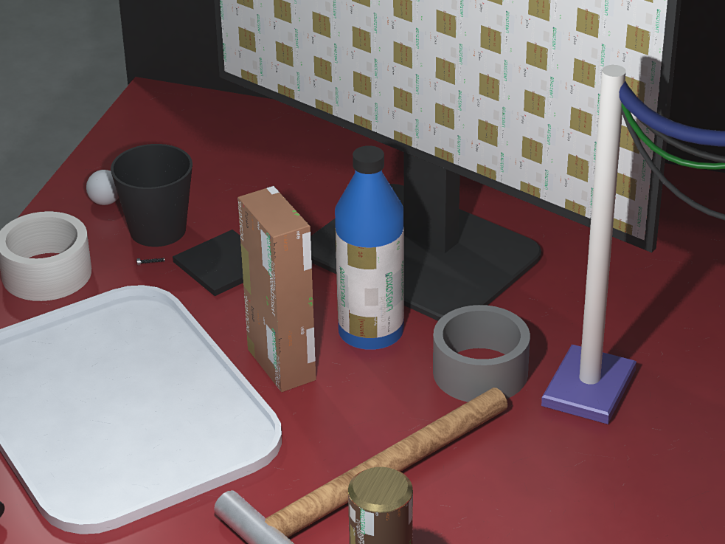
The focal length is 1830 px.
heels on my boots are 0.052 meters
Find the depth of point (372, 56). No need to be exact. 1.9 meters.
